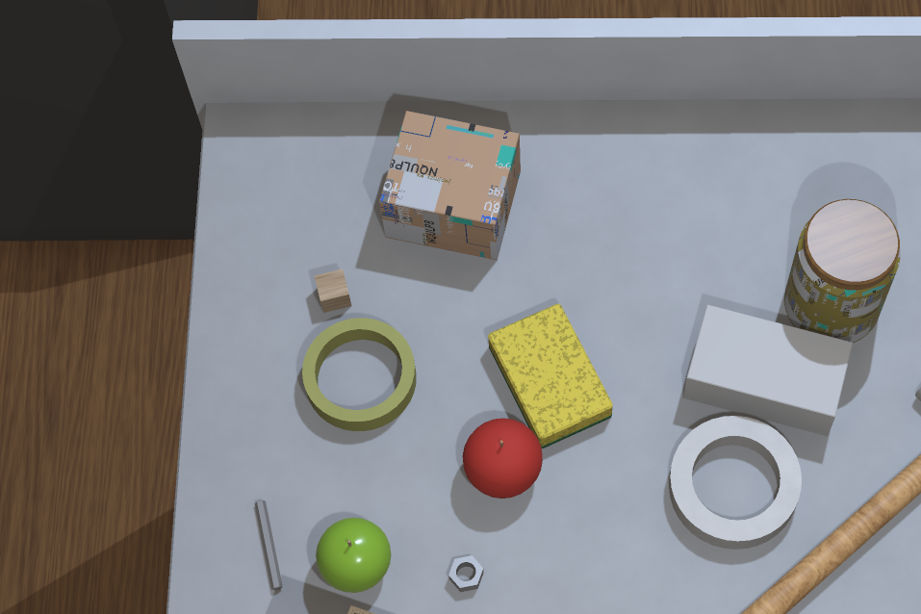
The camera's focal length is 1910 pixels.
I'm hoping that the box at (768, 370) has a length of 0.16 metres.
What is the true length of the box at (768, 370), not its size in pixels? About 0.13 metres, I think.
